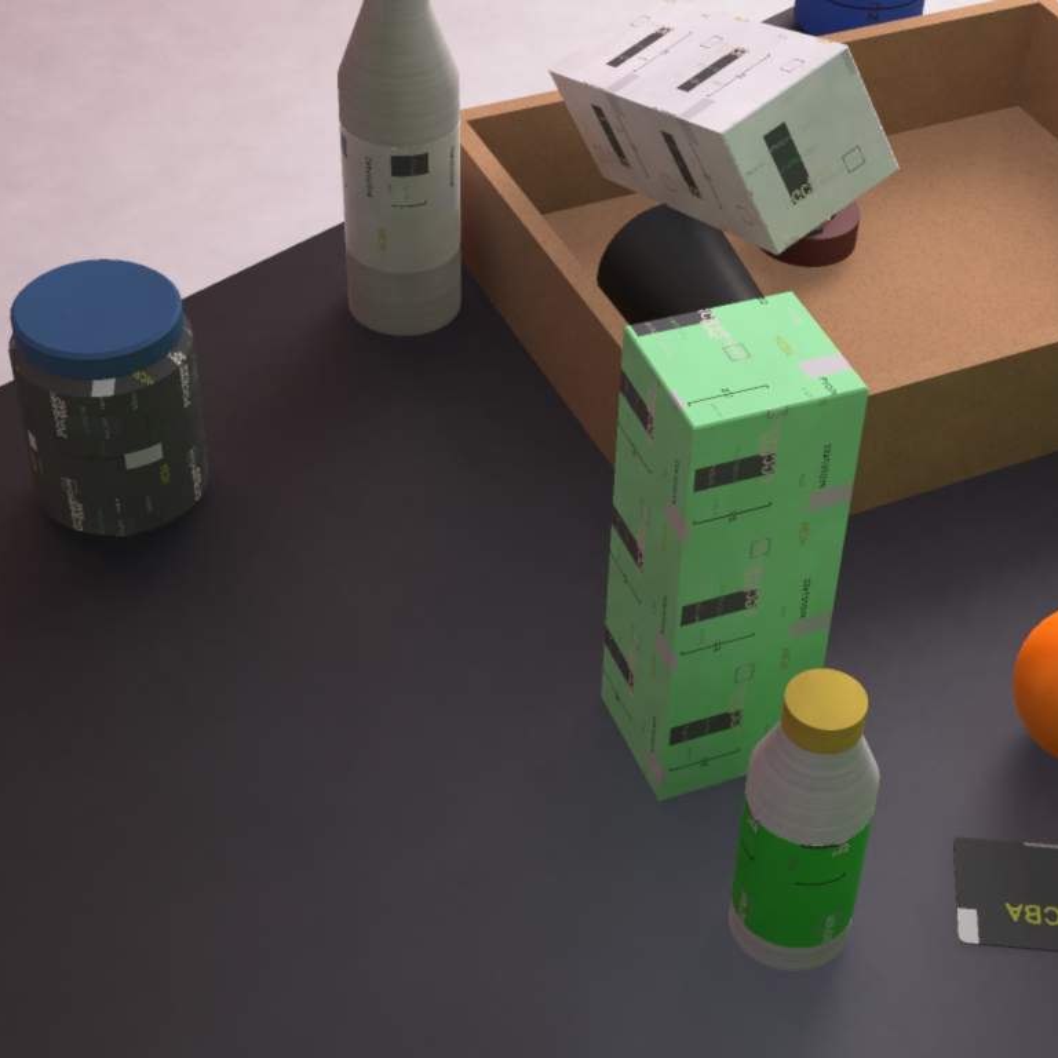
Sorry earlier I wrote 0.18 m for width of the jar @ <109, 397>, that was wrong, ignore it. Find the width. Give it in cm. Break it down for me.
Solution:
Distance ≈ 92.9 cm
Edges: (21, 411), (198, 382)
Span in pixels = √((198 - 21)² + (411 - 382)²) = 179 px
Focal length ≈ 2070 px
Real span = distance × span in pixels / focal length = 92.9 × 179 / 2070 = 8.0 cm
